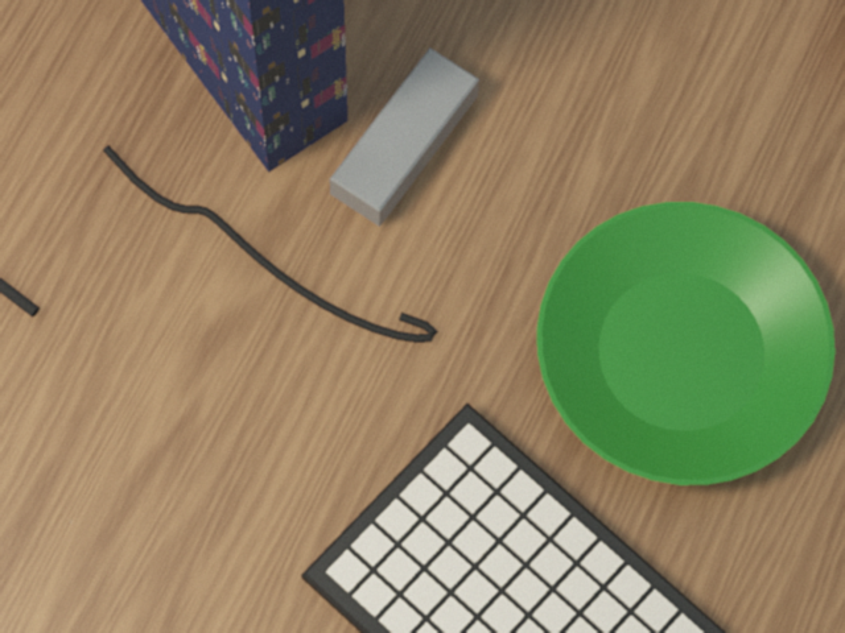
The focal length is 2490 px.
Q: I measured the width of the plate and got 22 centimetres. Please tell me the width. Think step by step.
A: True size ≈ 22.0 cm (given)
No estimate is needed, so the answer is 22.0 cm.
